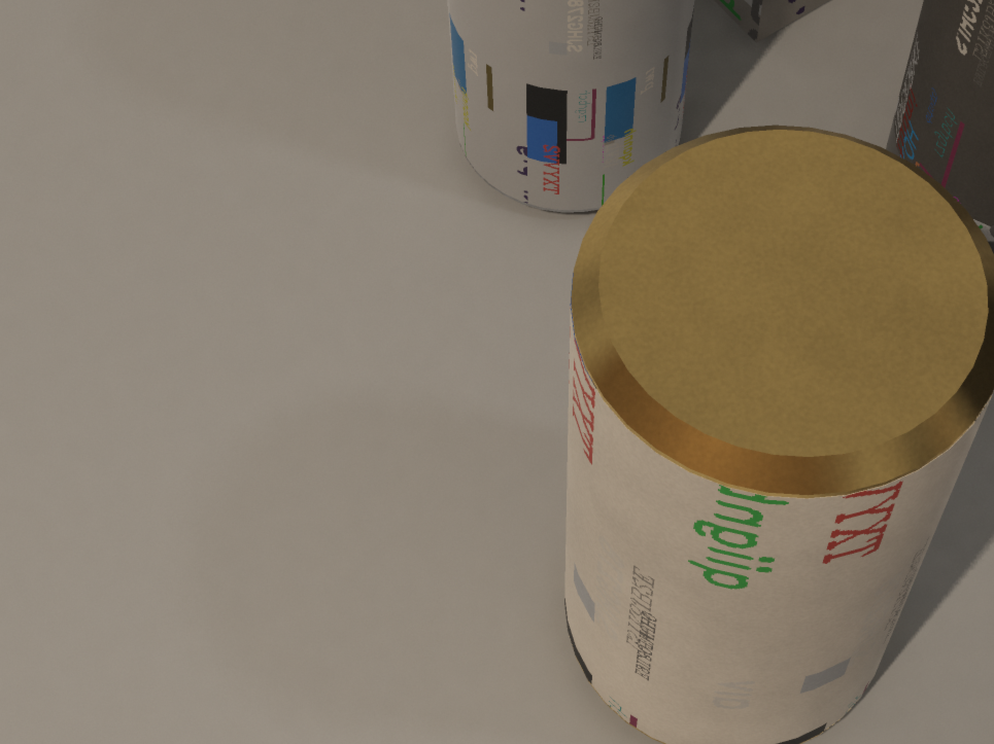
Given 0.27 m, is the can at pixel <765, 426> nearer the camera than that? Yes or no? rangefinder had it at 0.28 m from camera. No.
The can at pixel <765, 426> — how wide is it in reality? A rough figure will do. For the can at pixel <765, 426>, the width is 0.07 m.
